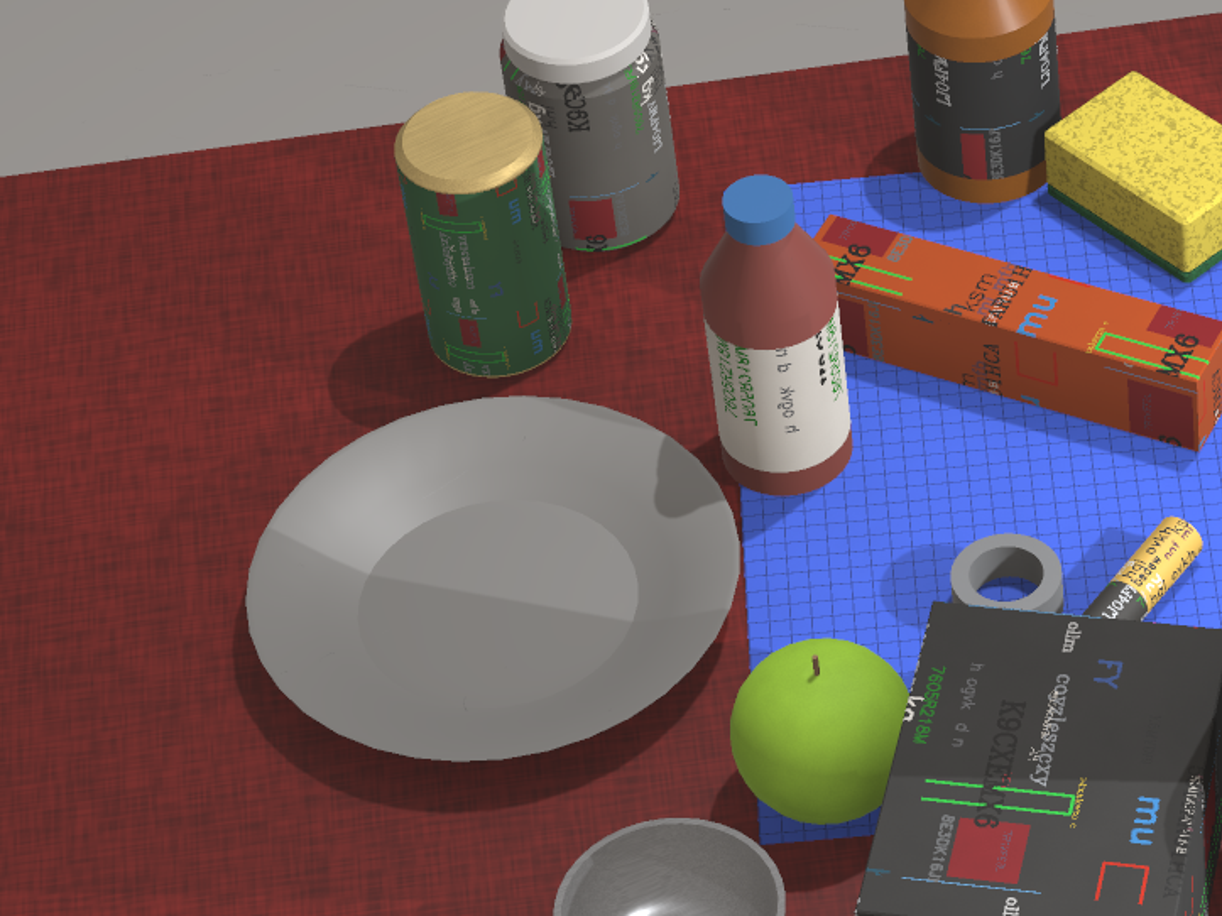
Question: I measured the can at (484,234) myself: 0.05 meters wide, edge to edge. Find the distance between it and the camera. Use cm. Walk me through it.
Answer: Physical size = 5.0 cm (from the question)
Endpoints: (413, 248), (554, 221)
Size in pixels = √((554 − 413)² + (248 − 221)²) = 144 px
Focal length ≈ 4940 px
Depth = focal length × physical size / size in pixels = 4940 × 5.0 / 144 = 171.5 cm
